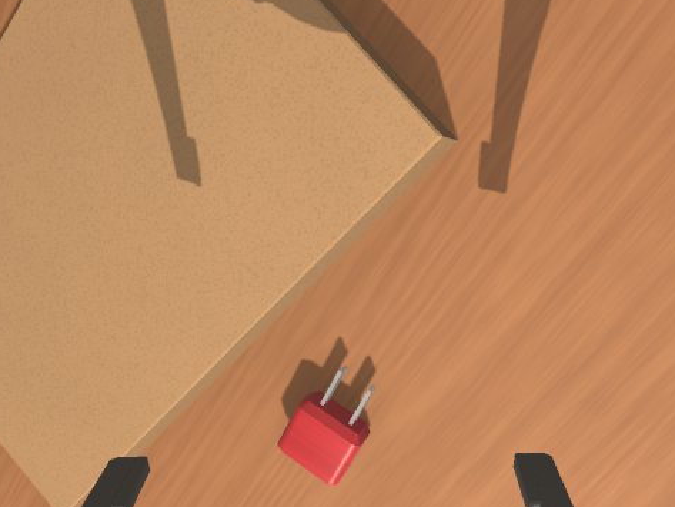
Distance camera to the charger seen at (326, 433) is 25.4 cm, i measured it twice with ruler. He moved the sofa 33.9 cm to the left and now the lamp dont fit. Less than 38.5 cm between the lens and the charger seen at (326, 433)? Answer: yes
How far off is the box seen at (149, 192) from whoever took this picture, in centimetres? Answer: 25.3 cm
